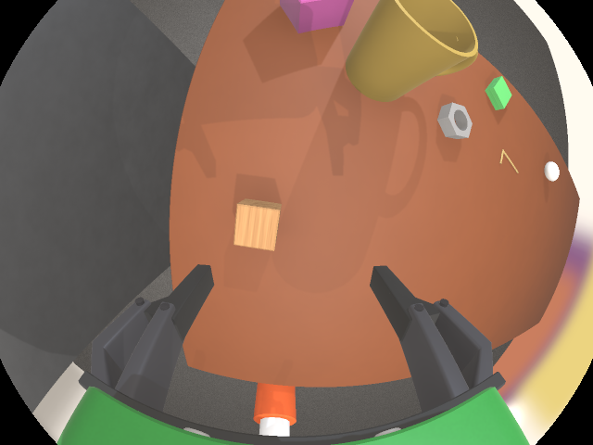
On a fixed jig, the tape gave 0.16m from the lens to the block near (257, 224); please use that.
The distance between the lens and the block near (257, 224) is 0.16m.
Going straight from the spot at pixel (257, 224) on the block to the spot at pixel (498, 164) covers 0.344m.
